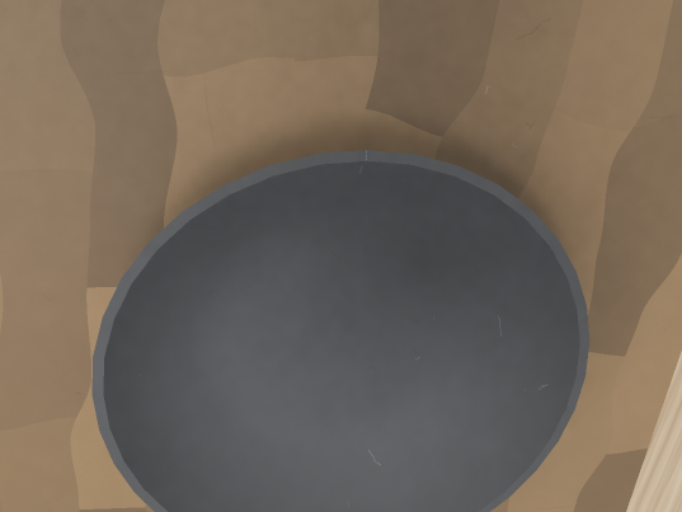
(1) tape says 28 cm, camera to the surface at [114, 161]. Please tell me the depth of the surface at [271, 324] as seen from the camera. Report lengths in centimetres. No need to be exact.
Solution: approximately 31 cm
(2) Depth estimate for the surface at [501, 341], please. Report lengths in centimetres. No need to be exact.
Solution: approximately 32 cm
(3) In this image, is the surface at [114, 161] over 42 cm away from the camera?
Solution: no
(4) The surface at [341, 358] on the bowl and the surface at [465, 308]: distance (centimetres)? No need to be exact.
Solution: approximately 5 cm
